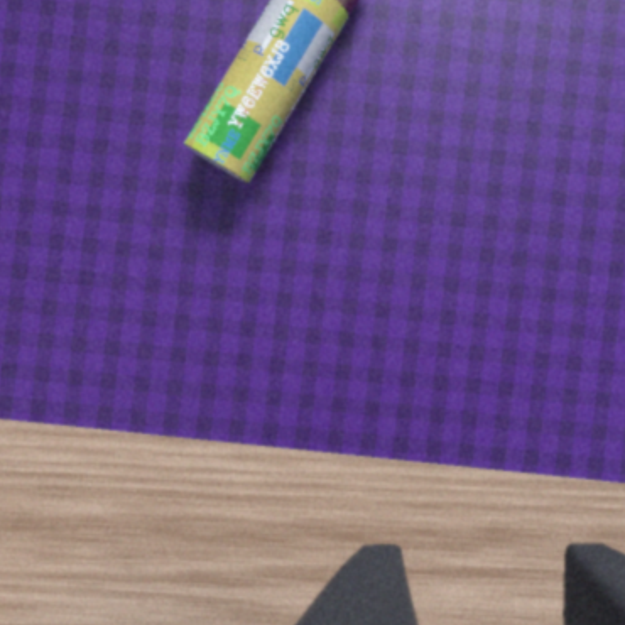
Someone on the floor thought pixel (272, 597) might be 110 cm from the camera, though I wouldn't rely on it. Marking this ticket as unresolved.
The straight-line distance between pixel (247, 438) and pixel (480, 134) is 11.4 cm.
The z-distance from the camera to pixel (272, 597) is 24.8 cm.
